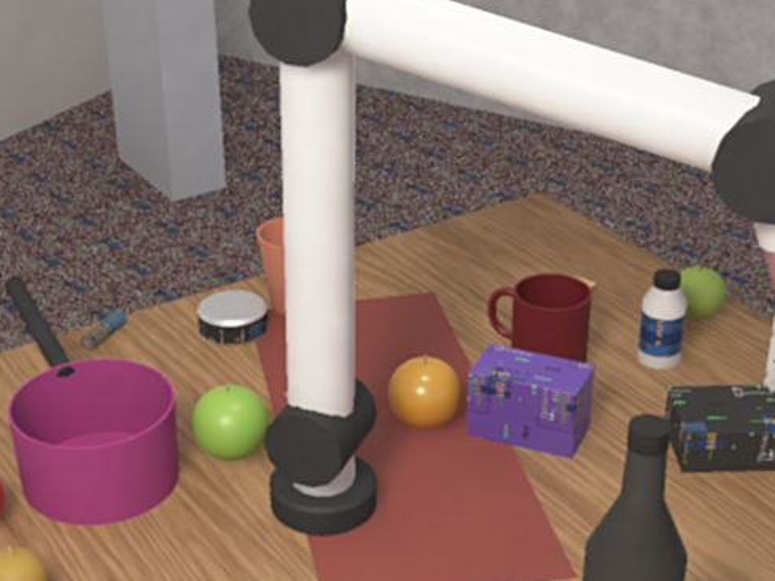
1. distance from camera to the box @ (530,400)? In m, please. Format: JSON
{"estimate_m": 1.52}
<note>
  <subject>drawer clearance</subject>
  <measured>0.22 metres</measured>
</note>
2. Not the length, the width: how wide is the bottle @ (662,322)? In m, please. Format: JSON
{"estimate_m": 0.05}
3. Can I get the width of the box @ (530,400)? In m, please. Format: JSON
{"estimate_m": 0.13}
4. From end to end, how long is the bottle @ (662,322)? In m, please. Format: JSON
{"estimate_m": 0.12}
